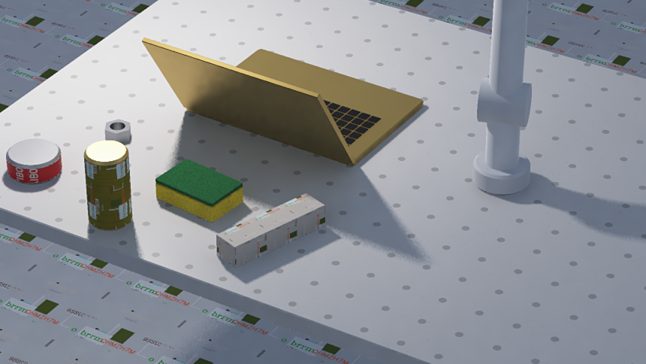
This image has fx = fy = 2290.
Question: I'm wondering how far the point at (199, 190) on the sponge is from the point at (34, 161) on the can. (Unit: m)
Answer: 0.27 m

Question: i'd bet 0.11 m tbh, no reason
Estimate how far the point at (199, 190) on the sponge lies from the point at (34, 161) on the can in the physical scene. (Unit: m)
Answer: 0.27 m

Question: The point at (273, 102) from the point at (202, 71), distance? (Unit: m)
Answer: 0.12 m

